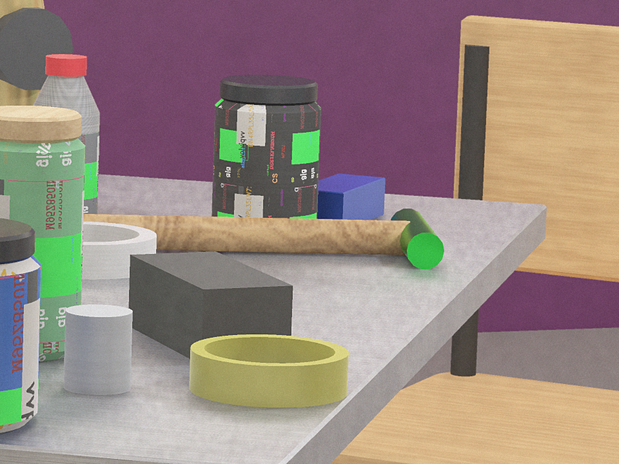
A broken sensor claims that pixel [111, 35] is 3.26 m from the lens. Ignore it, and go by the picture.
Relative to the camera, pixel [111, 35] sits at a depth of 5.82 m.
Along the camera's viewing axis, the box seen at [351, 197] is 2.45 m out.
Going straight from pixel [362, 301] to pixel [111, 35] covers 3.71 m.
